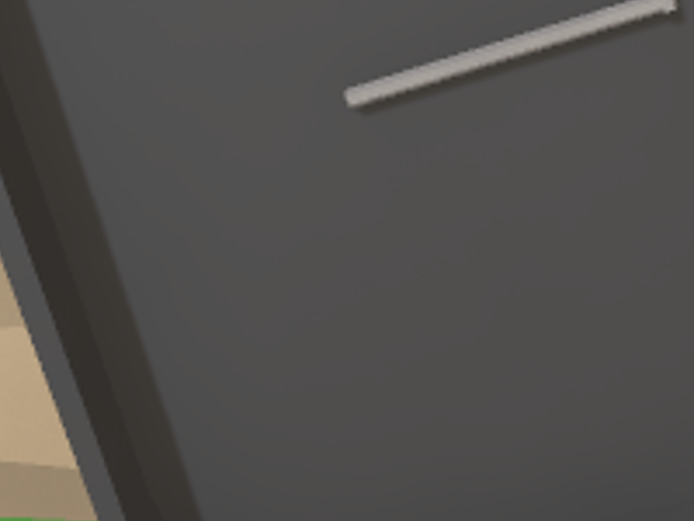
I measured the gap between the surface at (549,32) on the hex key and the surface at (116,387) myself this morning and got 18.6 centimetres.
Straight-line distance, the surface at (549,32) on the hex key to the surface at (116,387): 18.6 centimetres.
